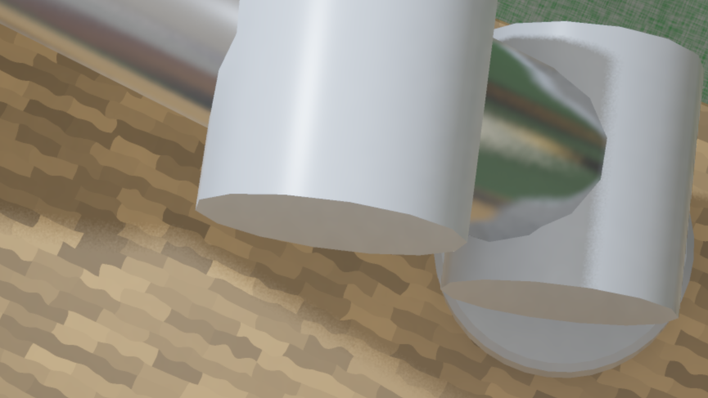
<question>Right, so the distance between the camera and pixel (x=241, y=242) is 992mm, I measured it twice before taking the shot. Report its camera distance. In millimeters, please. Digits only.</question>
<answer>992</answer>
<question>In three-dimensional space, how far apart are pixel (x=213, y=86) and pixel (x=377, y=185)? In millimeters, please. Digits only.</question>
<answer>83</answer>
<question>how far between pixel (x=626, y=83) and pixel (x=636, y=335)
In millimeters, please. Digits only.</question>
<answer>213</answer>
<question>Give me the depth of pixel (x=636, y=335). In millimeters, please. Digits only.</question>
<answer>928</answer>
